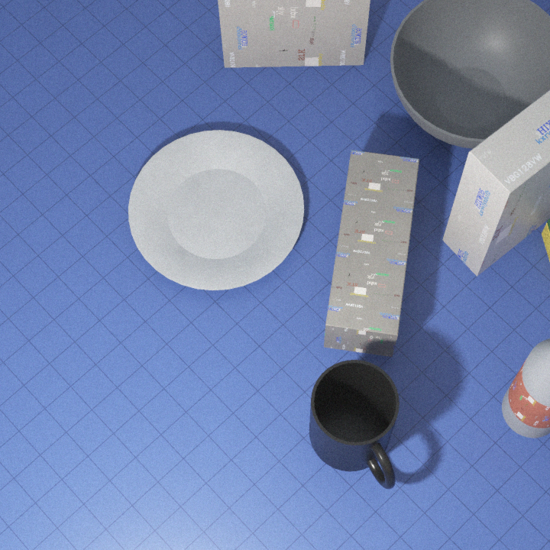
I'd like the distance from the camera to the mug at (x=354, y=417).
The camera is separated from the mug at (x=354, y=417) by 1206mm.
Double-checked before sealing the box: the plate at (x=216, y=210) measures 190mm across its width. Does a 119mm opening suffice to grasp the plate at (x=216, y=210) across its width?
no
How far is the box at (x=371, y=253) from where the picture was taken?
The box at (x=371, y=253) has a depth from the camera of 1219mm.
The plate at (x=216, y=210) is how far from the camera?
The plate at (x=216, y=210) is at a depth of 1314mm.
